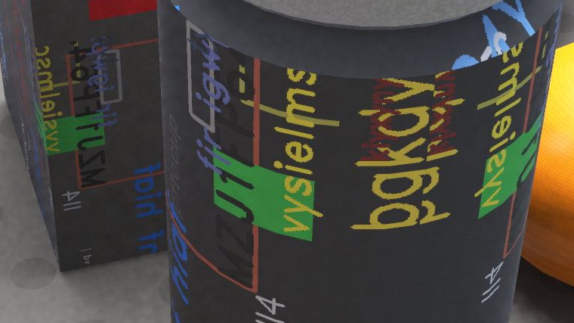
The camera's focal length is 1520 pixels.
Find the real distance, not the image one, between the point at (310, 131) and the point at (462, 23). Approximately 2.7 cm.
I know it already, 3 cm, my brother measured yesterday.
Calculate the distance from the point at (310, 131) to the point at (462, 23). It's 3 cm.
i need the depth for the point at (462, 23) That's 24.2 cm.
